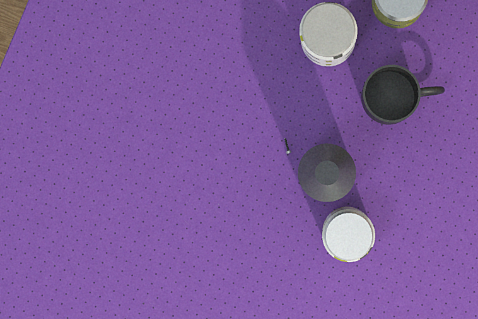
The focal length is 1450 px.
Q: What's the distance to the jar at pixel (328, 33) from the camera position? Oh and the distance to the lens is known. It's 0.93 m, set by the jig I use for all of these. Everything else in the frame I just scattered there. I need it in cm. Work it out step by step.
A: Distance from the camera = 93.0 cm (your figure)
There's nothing to calculate: the depth is 93.0 cm.
